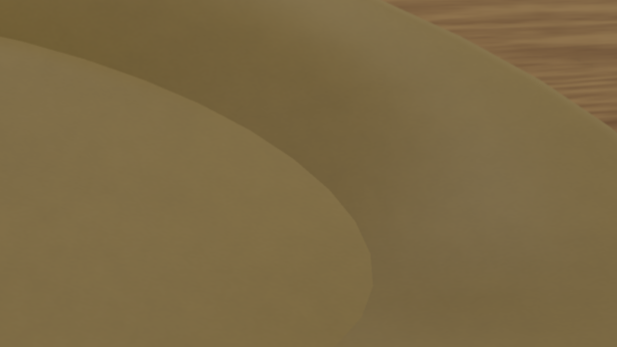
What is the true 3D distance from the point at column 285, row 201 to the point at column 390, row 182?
Approximately 1.8cm.
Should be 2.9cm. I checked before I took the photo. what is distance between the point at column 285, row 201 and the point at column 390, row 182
2.9cm
